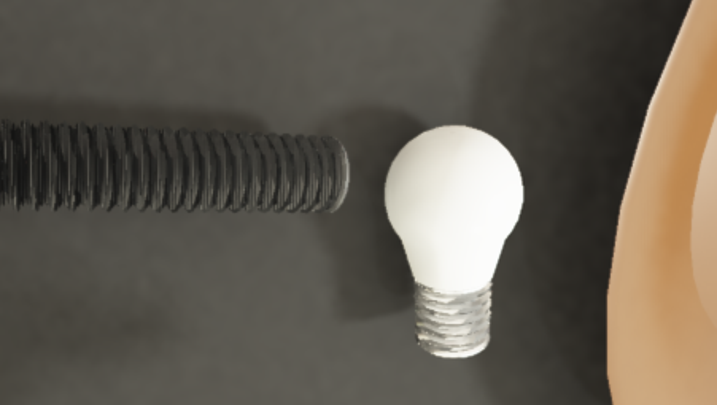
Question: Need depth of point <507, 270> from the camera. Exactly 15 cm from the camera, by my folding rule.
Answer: 15 cm.

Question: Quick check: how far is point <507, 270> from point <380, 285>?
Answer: About 3 cm.

